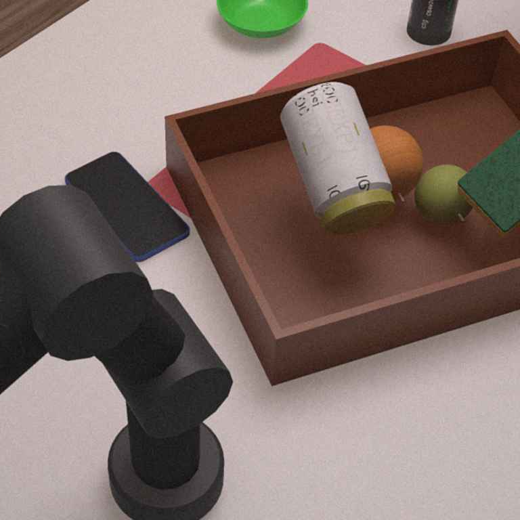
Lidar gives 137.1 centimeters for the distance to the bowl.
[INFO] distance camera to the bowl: 137.1 centimeters
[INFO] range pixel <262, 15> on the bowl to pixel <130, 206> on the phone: 35.1 centimeters
